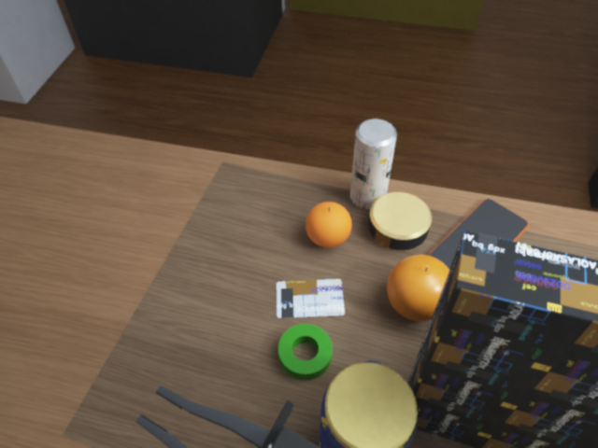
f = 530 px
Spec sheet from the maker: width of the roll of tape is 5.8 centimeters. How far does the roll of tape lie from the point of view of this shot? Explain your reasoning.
Actual size ≈ 5.8 cm (given)
Edges: (278, 352), (332, 352)
Apparent size = 332 - 278 = 54 px
Depth = focal length · actual size / apparent size = 530 · 5.8 / 54 = 56.9 cm
